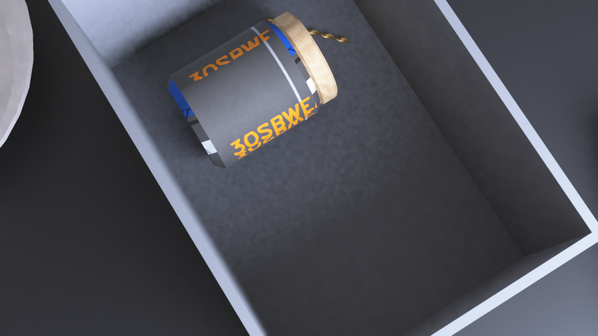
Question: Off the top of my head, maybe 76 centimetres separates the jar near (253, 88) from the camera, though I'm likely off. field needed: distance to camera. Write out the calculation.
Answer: Physical size ≈ 10.3 cm
Edge pixels: (190, 126), (319, 49)
Size in the image = √((319 − 190)² + (126 − 49)²) = 150 px
Focal length ≈ 940 px
Distance = focal length × physical size / size in the image = 940 × 10.3 / 150 = 64.5 cm
